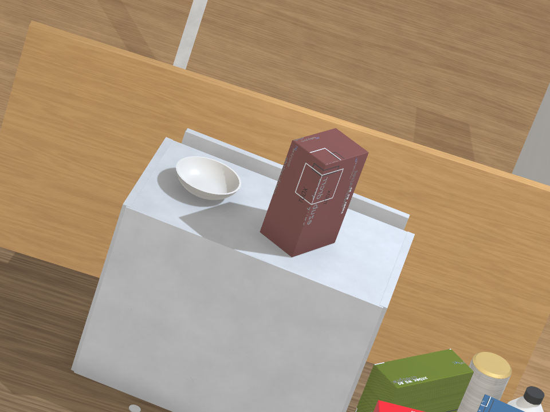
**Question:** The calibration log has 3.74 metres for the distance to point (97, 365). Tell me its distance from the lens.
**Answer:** 3.74 metres

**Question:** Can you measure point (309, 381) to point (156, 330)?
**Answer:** approx. 0.27 metres

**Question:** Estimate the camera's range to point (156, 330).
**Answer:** approx. 3.68 metres

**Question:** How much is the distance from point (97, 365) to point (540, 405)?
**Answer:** approx. 0.78 metres

